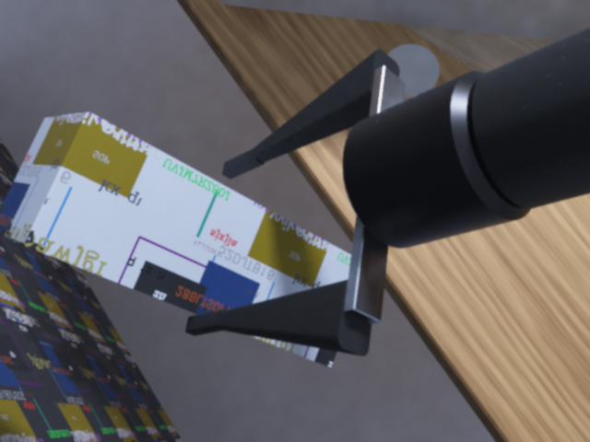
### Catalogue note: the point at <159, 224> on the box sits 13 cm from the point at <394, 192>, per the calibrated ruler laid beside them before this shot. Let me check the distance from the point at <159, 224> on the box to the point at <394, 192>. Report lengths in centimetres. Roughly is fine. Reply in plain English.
According to the information above, 13 cm.

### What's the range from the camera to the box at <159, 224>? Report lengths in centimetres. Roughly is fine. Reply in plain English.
It's 33 cm away.

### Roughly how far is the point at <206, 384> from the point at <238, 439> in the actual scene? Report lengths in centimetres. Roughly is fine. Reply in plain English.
11 cm

